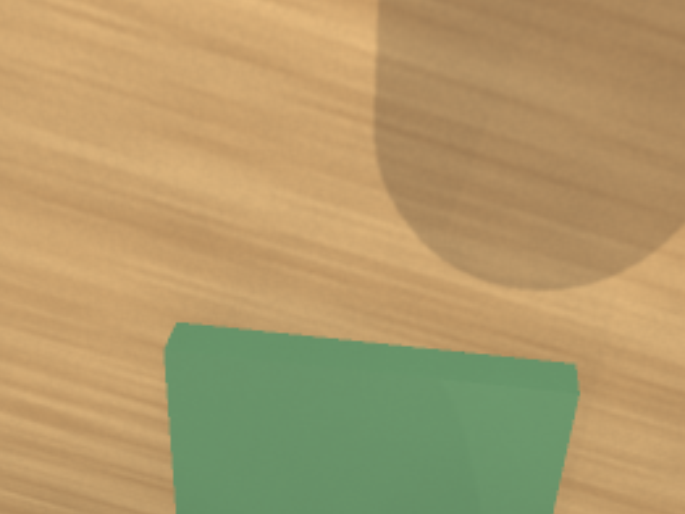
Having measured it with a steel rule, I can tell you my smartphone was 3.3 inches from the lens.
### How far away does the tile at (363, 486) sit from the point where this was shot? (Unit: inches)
about 5.1 inches

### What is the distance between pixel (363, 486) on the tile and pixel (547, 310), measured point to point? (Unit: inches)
about 1.4 inches

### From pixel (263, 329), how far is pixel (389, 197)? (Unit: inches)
about 1 inch

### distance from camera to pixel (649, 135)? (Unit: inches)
about 4.2 inches

